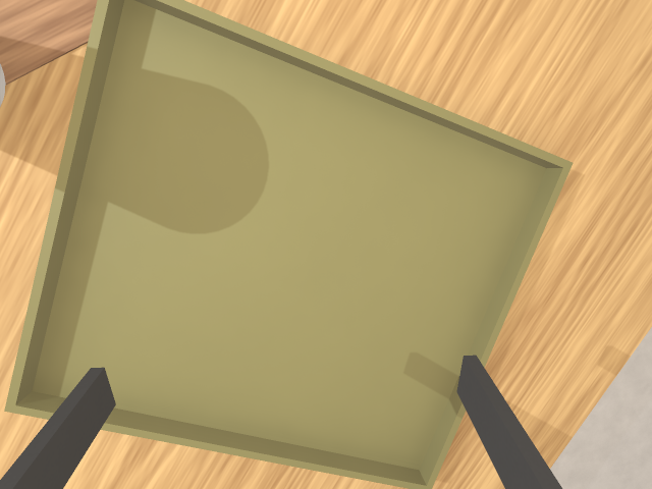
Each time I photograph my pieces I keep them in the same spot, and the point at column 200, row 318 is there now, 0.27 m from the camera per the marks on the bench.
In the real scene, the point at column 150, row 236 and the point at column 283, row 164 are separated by 0.109 m, point to point.
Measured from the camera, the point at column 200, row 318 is 0.27 m away.
